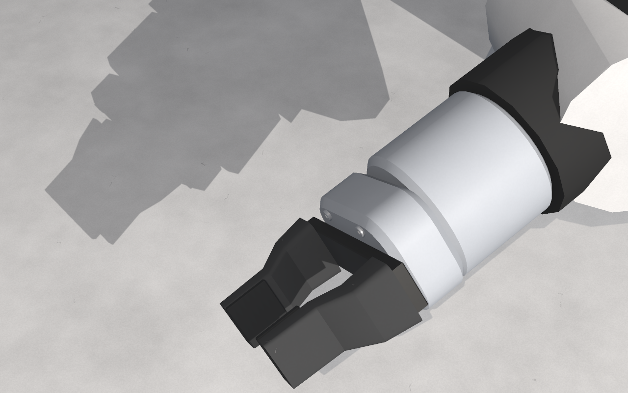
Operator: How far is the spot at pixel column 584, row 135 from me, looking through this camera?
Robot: 389 mm
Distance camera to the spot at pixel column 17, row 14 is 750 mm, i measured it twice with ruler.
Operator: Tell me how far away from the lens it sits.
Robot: 750 mm
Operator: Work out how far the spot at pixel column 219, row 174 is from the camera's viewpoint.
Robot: 614 mm
